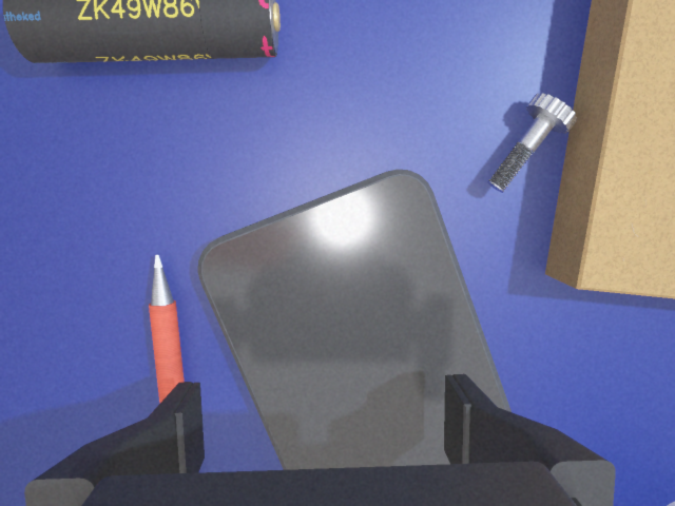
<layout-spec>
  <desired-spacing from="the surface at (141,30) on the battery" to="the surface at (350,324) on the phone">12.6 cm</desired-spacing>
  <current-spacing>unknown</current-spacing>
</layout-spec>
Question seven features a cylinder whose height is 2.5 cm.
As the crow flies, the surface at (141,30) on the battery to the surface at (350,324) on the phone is 10.2 cm.
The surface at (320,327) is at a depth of 15.7 cm.
